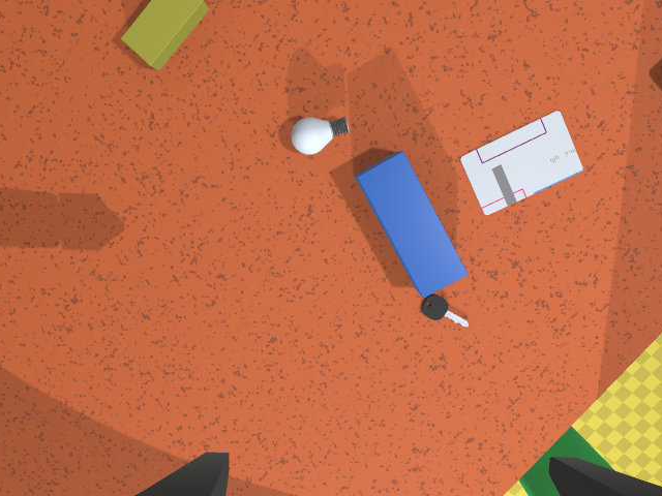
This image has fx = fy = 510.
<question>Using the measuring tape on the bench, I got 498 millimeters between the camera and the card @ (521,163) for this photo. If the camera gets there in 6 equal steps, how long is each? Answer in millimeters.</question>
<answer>83</answer>
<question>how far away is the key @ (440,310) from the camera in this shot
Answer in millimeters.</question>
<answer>516</answer>
